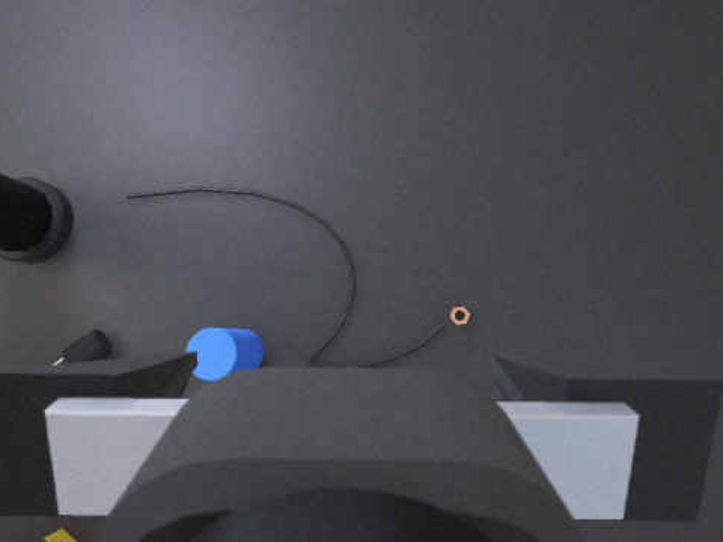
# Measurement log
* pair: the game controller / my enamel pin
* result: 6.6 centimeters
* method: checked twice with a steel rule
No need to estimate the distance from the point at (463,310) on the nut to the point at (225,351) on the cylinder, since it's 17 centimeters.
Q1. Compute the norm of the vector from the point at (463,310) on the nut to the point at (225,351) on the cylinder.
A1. 17 centimeters

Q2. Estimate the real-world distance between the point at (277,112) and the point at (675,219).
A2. 31.4 centimeters

